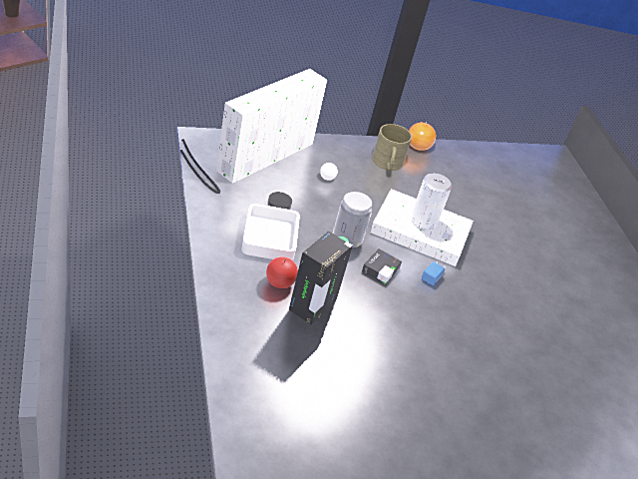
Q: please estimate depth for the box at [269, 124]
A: 194 cm
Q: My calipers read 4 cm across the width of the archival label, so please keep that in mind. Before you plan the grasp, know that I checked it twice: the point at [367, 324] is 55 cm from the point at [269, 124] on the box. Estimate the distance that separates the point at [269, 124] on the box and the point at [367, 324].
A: 55 cm
